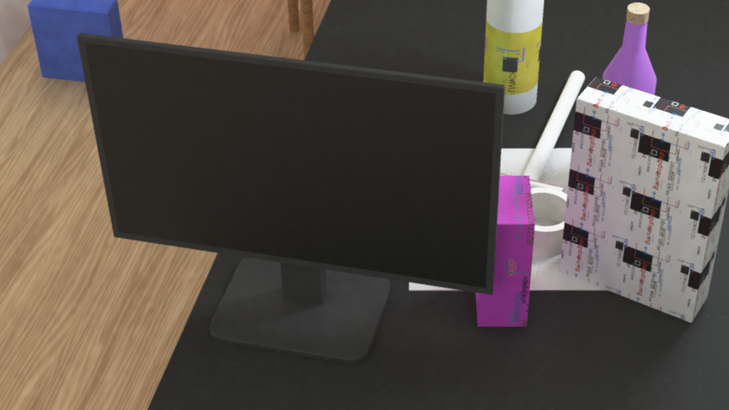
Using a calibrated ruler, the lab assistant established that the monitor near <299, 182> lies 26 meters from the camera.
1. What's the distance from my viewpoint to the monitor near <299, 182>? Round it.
About 1.7 meters, going by the photo. Is 26 meters a typo?
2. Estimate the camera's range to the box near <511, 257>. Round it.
1.7 meters.
